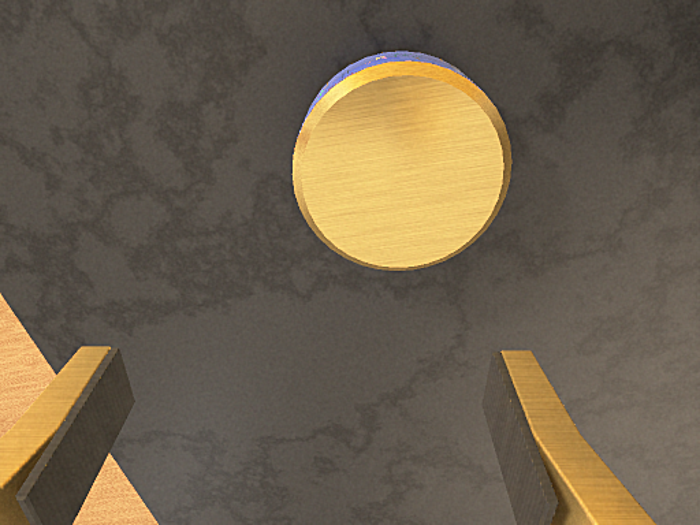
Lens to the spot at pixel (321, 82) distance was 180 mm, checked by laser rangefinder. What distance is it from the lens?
180 mm.
